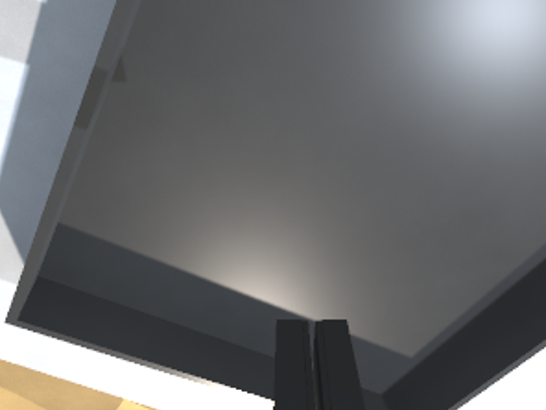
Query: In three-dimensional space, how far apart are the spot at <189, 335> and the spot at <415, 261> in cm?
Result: 12.9 cm
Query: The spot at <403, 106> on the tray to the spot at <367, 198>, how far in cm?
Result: 4.6 cm
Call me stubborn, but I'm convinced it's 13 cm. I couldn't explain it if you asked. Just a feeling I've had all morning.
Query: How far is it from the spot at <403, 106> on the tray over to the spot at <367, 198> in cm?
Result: 4.6 cm
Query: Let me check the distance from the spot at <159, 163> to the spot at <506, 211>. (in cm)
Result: 16.1 cm
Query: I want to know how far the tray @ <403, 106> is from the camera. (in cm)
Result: 21.5 cm
